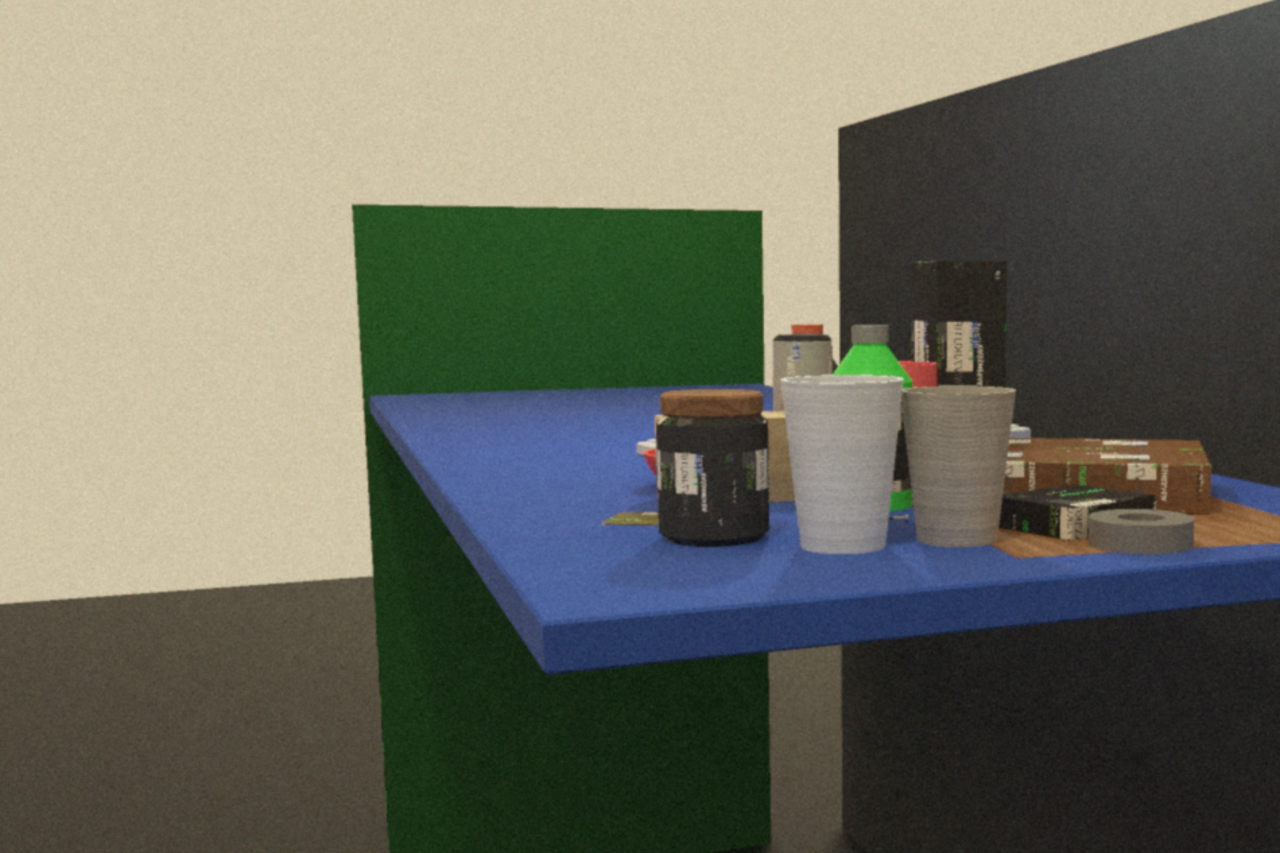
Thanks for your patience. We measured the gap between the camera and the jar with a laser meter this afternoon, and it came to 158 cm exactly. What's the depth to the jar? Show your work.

Depth = 158.0 cm (as stated)
So the depth is 158.0 cm.
